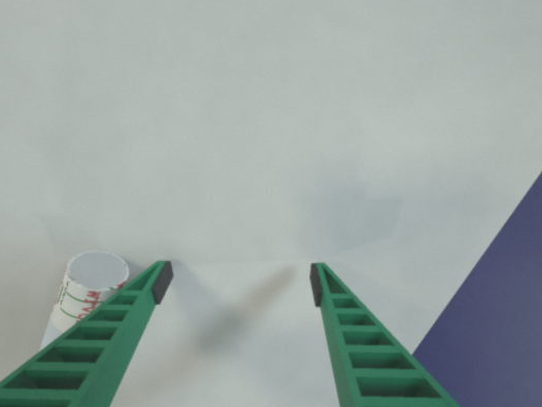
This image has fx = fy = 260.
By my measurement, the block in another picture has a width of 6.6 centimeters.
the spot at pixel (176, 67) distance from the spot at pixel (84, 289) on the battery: 7 centimeters
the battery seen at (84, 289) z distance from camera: 8 centimeters
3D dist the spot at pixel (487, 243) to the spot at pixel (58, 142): 16 centimeters
